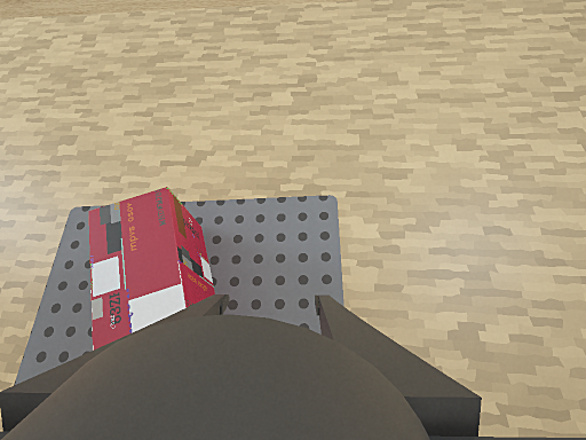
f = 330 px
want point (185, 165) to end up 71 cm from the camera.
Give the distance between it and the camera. roughly 42.7 cm
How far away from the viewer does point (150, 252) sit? roughly 27.4 cm
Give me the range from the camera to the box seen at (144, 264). roughly 27 cm
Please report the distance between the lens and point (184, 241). roughly 30.1 cm
